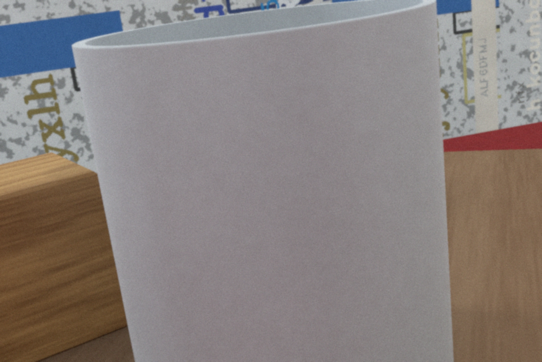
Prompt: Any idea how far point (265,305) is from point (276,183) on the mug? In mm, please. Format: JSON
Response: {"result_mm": 28}

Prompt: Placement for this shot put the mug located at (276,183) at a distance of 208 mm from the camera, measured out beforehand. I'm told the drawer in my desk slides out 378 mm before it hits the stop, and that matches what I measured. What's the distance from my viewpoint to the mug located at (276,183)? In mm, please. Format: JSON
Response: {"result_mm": 208}

